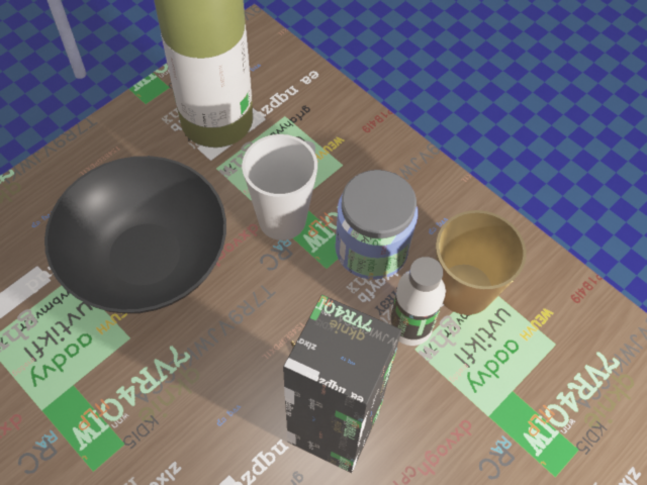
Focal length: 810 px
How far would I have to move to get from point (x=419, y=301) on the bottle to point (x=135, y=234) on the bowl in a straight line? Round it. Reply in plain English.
Around 33cm.
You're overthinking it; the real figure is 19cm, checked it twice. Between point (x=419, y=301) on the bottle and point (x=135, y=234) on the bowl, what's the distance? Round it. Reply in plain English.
According to the information above, 19cm.
